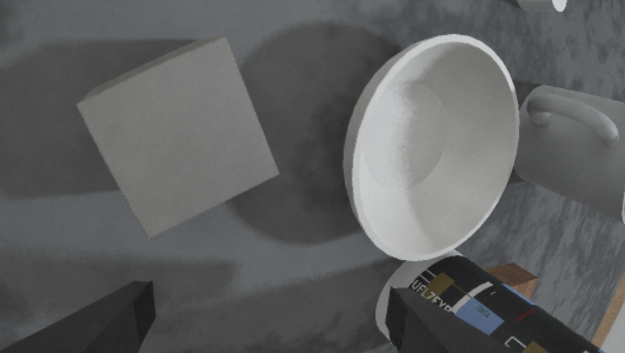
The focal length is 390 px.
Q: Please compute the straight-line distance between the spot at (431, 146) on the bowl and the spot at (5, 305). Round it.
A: ~9 inches.
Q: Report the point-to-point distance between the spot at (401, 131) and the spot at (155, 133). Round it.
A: ~5 inches.
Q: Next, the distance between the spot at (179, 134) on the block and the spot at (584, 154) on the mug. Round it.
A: ~8 inches.
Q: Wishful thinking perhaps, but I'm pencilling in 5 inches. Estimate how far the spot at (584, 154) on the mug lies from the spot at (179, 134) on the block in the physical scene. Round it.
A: ~8 inches.
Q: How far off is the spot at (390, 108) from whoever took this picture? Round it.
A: ~7 inches.
